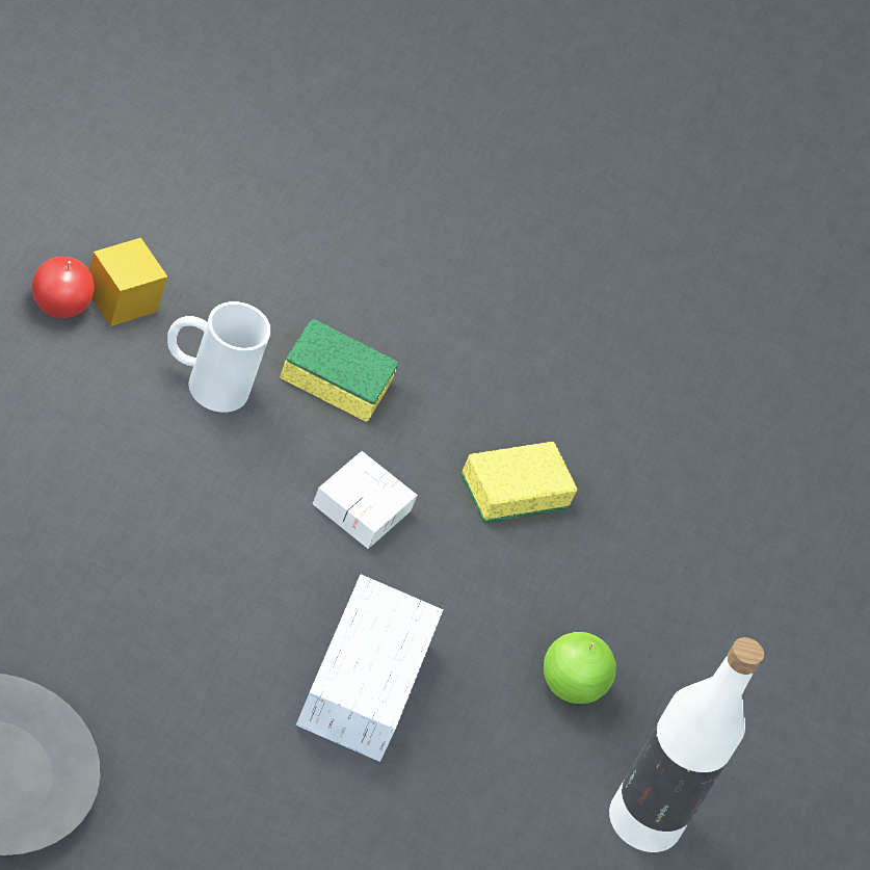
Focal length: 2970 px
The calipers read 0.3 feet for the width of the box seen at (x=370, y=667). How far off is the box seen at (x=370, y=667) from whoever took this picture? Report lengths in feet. 9.8
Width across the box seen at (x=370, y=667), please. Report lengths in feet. 0.3
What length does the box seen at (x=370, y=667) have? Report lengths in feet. 0.6
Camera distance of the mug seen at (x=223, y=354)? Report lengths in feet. 10.4
